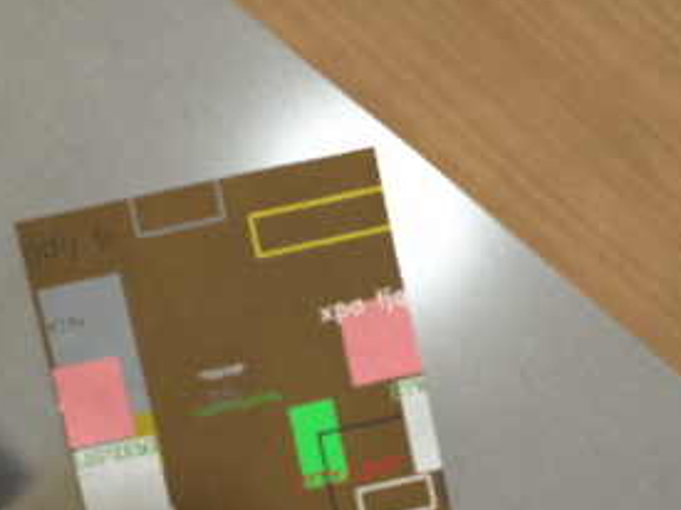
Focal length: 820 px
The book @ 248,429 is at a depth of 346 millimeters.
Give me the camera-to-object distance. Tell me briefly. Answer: From what you told me, 346 millimeters.
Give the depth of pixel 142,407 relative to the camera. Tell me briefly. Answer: Depth: 340 millimeters.
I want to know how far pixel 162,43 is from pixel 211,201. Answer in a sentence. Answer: I get 77 millimeters.
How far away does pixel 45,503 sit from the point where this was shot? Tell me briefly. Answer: Depth: 358 millimeters.
